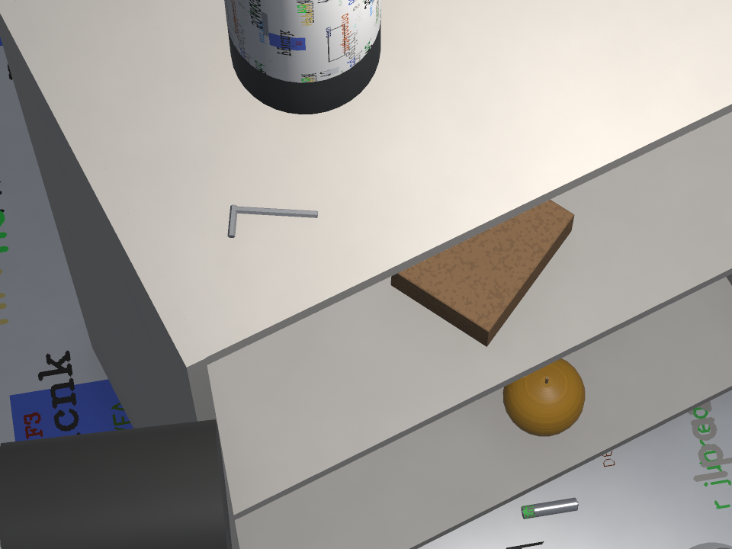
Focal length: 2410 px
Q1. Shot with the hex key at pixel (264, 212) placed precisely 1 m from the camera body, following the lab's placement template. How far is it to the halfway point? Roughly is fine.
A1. It works out to 0.5 m.

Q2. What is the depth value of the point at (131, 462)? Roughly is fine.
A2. That's 0.9 m.

